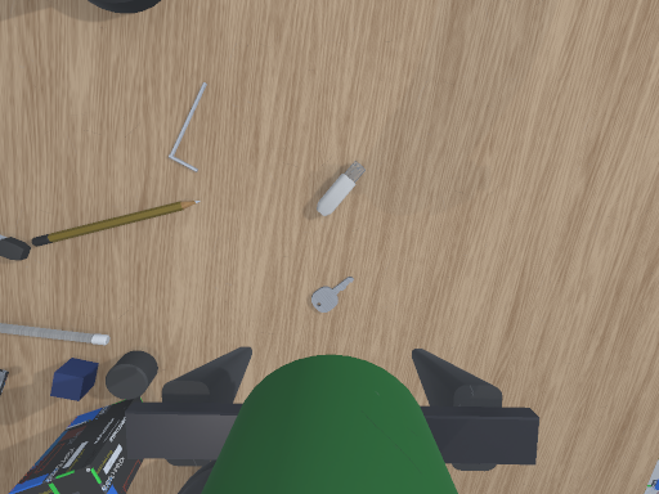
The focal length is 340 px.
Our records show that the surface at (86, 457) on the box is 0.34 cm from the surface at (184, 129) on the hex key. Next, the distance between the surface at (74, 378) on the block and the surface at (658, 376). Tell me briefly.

It's about 60.2 cm.

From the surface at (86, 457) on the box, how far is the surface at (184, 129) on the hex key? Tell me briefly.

That 0.34 cm doesn't fit this picture. I'd estimate 26.7 cm.

